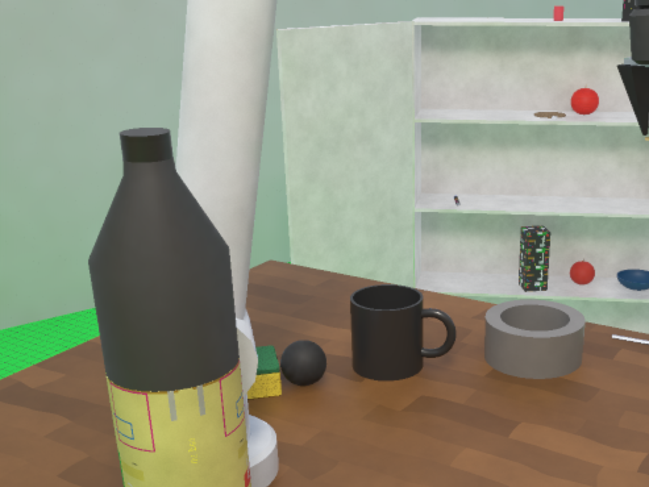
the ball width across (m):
0.05
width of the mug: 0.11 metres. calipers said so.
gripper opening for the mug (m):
0.11
